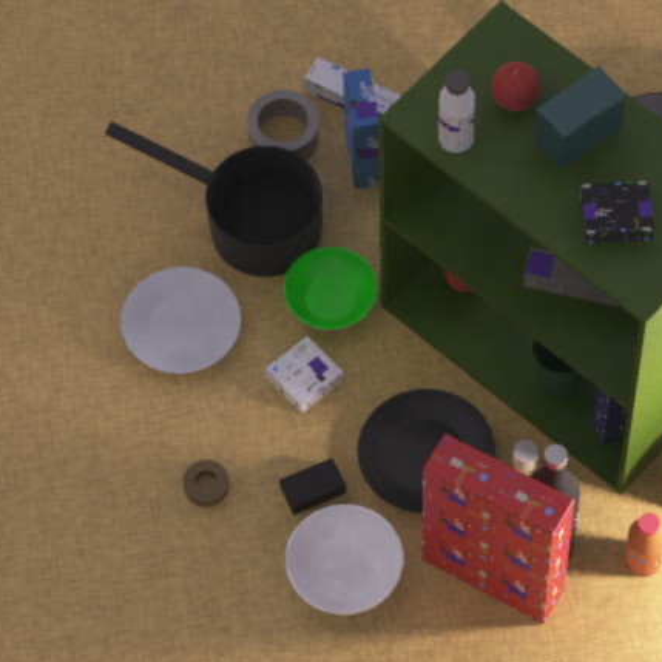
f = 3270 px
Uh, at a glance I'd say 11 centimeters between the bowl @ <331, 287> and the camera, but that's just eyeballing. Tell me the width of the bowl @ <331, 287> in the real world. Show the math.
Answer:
Distance from the camera ≈ 474.6 cm
Endpoints: (284, 288), (377, 288)
Apparent size = 377 − 284 = 93 px
Actual size = distance from the camera × apparent size / focal length = 474.6 × 93 / 3270 = 13.5 cm
